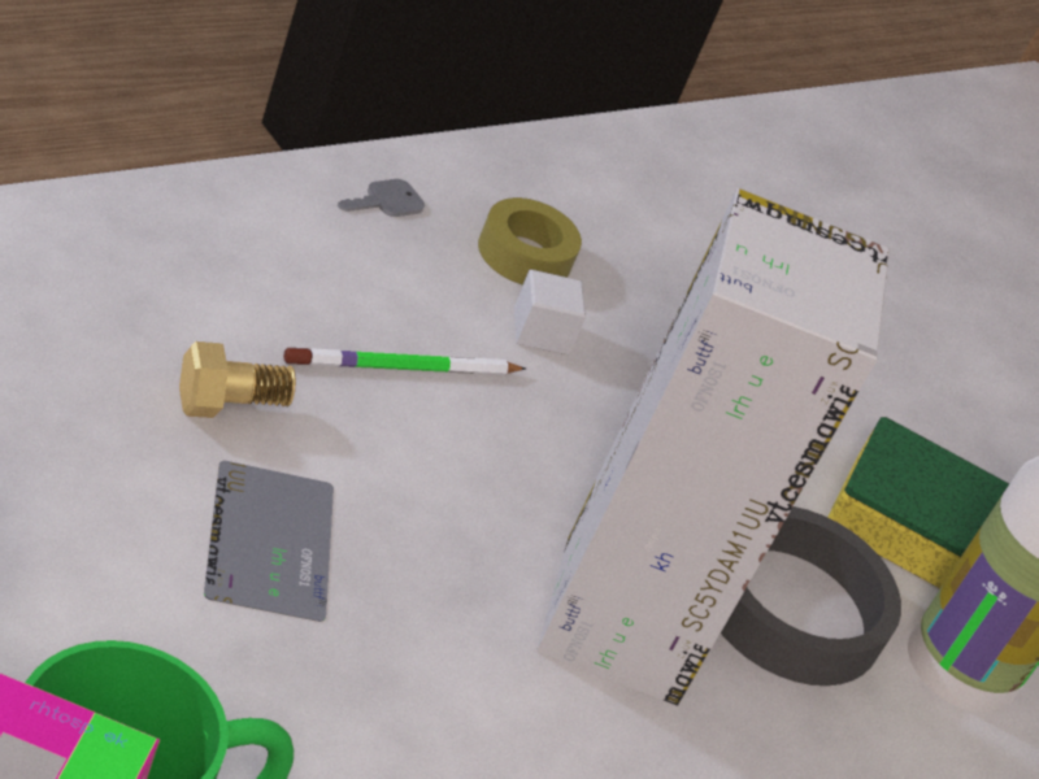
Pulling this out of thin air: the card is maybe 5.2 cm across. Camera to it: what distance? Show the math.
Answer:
Physical size ≈ 5.4 cm
Endpoints: (210, 533), (329, 548)
Apparent size = √((329 − 210)² + (548 − 533)²) = 120 px
Focal length ≈ 2100 px
Distance = focal length × physical size ÷ apparent size = 2100 × 5.4 ÷ 120 = 94.5 cm
